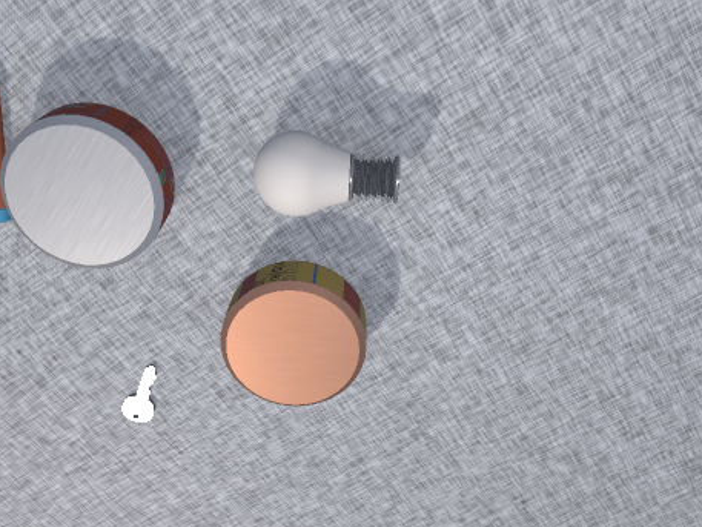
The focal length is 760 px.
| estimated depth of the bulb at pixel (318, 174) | 0.389 m. |
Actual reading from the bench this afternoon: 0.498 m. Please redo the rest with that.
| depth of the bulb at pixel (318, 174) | 0.498 m. |
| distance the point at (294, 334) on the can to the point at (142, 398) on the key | 0.164 m. |
